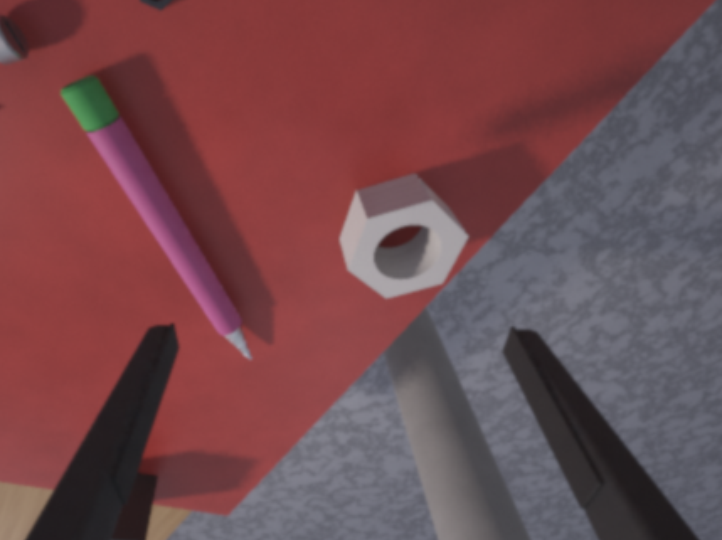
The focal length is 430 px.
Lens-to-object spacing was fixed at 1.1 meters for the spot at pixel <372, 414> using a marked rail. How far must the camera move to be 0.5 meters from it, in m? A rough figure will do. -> 0.6 meters
